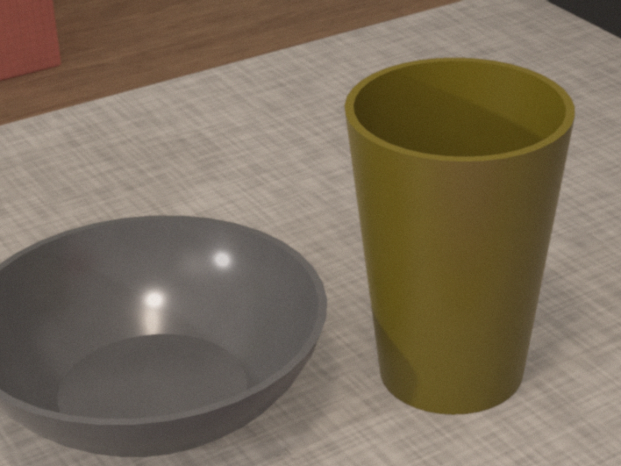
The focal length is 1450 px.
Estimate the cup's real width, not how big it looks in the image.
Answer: It's about 6.4 cm across.
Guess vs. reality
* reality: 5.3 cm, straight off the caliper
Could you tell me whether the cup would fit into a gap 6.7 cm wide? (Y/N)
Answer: Y
